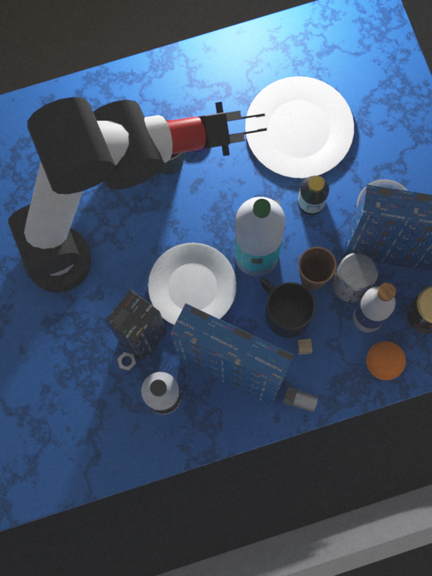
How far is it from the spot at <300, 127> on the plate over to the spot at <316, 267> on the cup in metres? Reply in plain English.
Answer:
roughly 0.3 m
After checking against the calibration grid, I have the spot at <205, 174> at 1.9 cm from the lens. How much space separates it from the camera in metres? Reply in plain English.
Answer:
I think there's been a mix-up: it looks like 1.92 m, not 1.9 cm.
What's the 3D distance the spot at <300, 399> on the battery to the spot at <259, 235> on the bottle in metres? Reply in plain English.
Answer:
I get 0.35 m.
